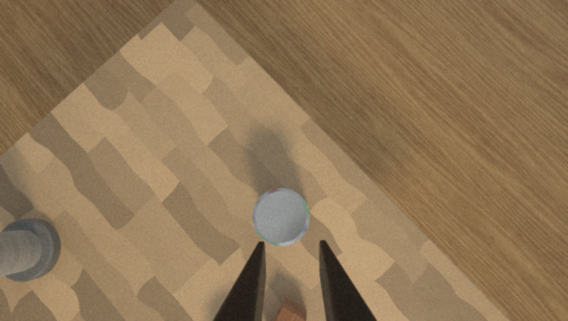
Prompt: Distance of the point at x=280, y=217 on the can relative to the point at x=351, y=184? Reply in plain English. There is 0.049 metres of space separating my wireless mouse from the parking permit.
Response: About 0.161 metres, straight-line.

